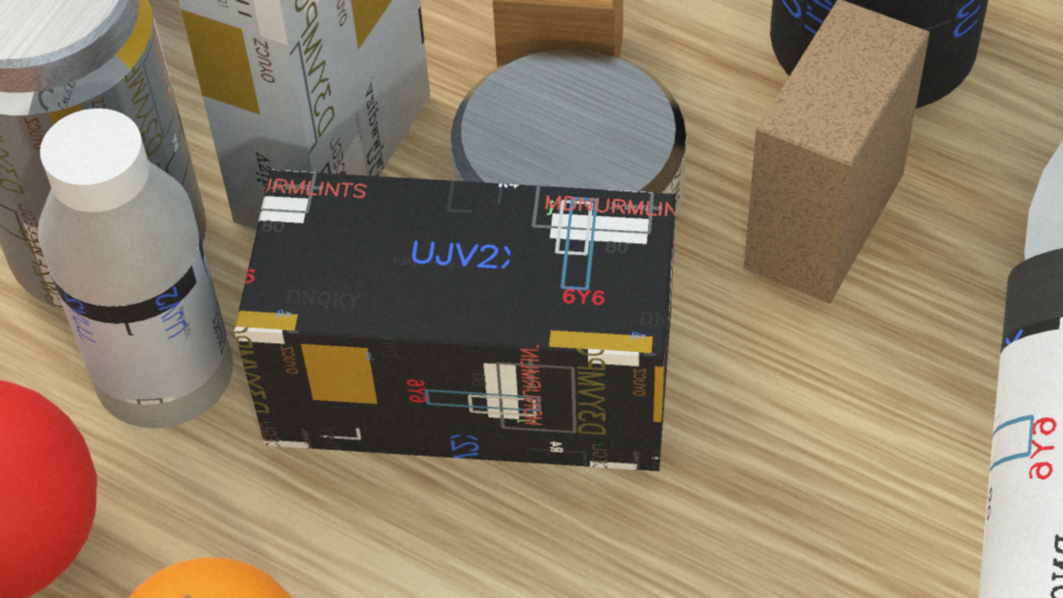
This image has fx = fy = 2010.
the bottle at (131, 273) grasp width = 4.7 cm
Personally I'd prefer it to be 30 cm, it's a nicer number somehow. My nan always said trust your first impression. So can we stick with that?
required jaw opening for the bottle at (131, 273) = 4.7 cm
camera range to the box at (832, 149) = 65.9 cm
